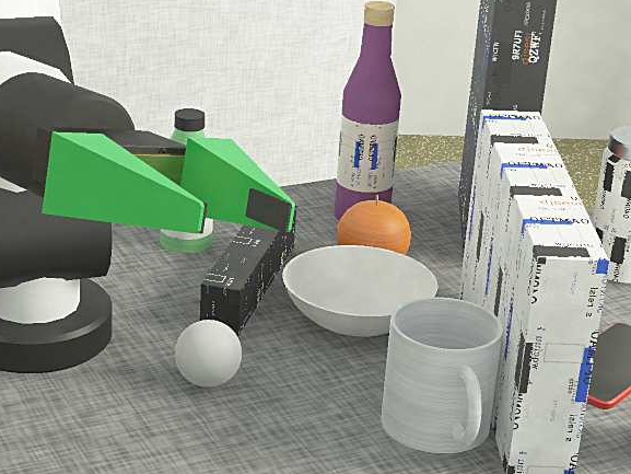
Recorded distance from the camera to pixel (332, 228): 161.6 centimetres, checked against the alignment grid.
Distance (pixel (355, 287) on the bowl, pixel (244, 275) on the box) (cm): 12.8
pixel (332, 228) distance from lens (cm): 161.6
